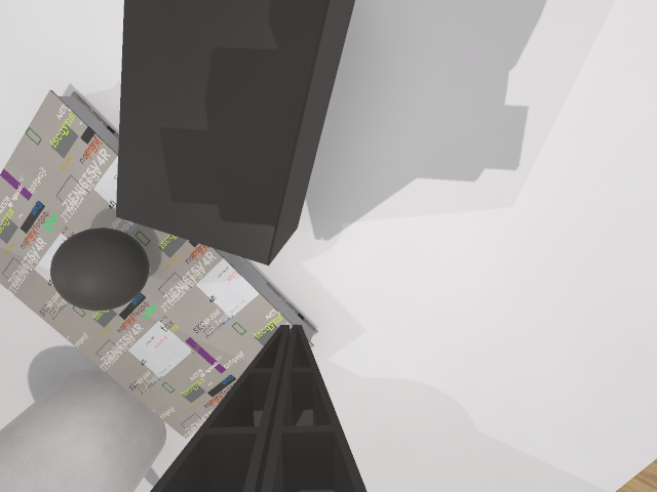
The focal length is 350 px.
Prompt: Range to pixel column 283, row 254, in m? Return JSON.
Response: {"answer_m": 0.19}

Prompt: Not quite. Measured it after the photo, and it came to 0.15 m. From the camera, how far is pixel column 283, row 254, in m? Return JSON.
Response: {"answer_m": 0.15}

